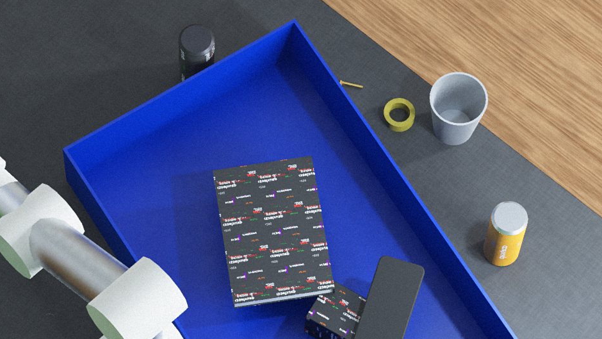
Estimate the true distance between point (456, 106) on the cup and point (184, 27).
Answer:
0.43 m
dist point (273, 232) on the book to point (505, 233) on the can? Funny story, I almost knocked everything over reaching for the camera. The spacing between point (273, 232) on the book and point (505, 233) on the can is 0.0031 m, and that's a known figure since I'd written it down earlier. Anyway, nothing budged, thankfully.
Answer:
0.0031 m can't be right. It looks like about 0.34 m.
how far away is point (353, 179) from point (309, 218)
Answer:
0.14 m
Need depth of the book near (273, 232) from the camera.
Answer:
4.06 m
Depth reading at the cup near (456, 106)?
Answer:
4.22 m
